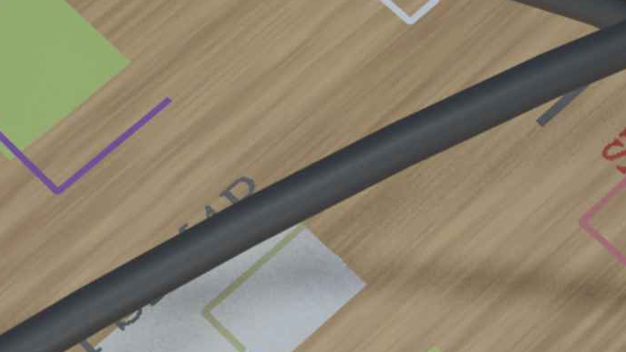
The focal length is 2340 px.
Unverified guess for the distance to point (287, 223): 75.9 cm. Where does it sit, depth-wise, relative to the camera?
31.9 cm.
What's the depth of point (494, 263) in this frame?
54.6 cm.
